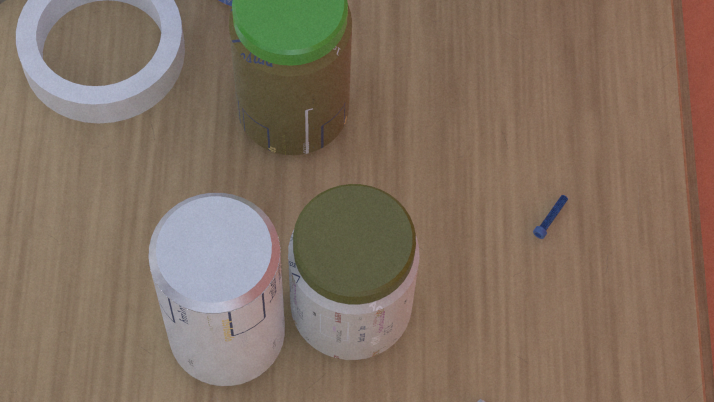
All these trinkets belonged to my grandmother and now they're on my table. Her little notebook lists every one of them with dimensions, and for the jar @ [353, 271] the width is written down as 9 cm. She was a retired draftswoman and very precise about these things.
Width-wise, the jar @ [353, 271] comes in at 9 cm.
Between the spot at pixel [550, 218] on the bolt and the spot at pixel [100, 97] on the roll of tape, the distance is 37 cm.
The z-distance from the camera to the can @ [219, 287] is 101 cm.
